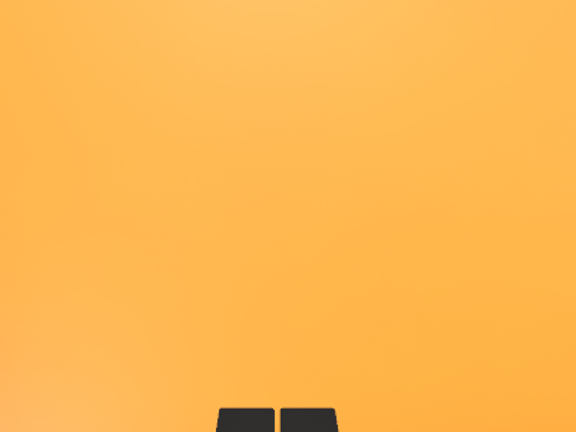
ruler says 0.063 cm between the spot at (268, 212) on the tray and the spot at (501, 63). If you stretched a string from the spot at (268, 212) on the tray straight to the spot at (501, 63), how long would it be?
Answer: That 0.063 cm doesn't fit this picture. I'd estimate 0.063 m.
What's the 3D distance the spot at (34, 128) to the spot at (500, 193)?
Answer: 0.111 m
